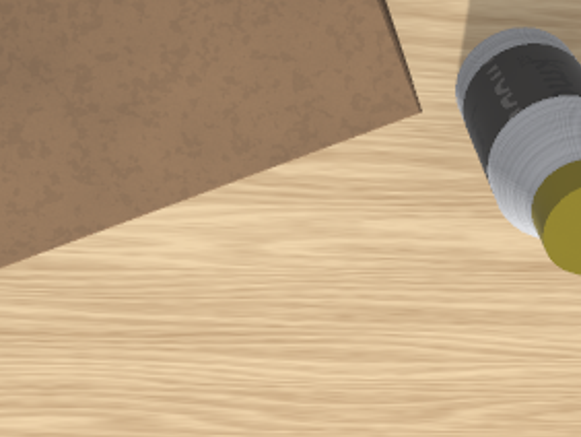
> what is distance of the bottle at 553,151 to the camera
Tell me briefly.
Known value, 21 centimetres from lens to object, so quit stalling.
Measured from the camera, the bottle at 553,151 is 21 centimetres away.
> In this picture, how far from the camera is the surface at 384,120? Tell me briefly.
The camera is separated from the surface at 384,120 by 20 centimetres.
